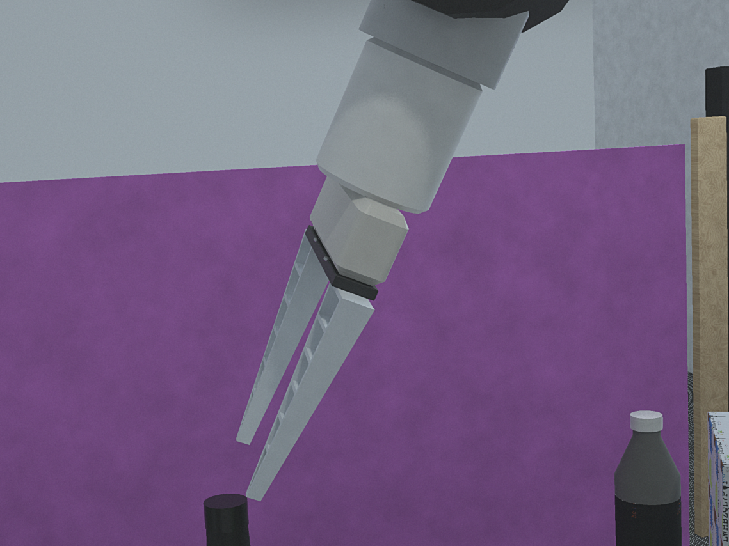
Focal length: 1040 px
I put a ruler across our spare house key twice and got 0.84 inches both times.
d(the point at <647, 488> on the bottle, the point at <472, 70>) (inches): 24.1
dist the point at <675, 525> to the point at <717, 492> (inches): 6.6
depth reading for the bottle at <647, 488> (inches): 38.5
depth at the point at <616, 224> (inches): 51.3
